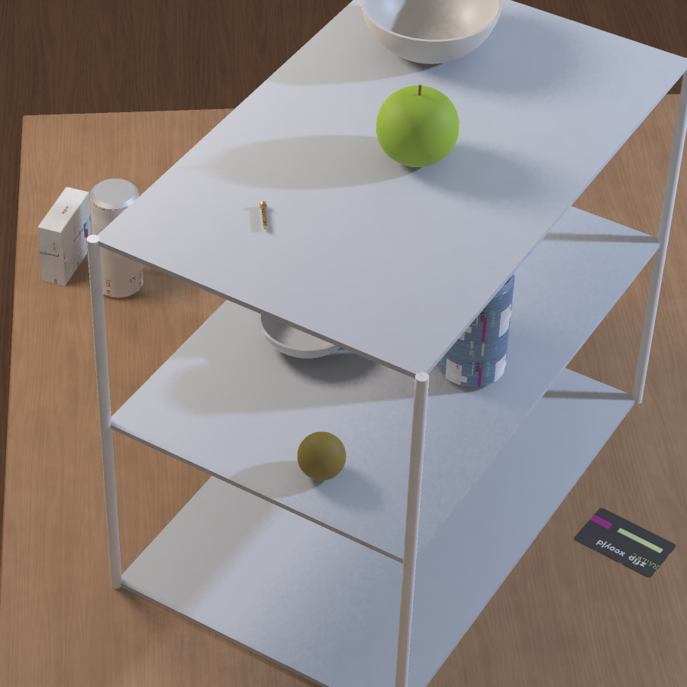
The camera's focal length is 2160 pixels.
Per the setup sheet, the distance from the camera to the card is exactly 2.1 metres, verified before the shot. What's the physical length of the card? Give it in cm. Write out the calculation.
Distance = 210.0 cm, as given
Edge pixels: (587, 523), (663, 561)
Apparent size = sqrt((663 - 587)^2 + (561 - 523)^2) = 85 px
Real size = distance * apparent size / focal length = 210.0 * 85 / 2160 = 8.3 cm
